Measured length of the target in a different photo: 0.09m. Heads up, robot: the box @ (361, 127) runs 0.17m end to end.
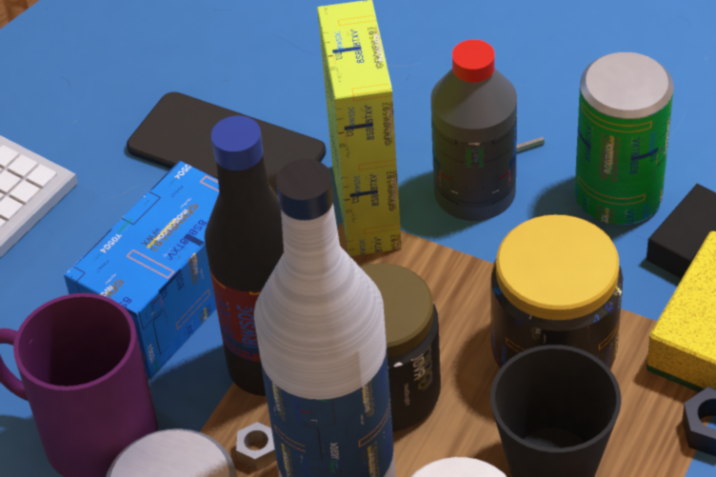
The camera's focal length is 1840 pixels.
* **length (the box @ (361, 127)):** 0.17m
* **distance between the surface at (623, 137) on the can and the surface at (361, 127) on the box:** 0.17m
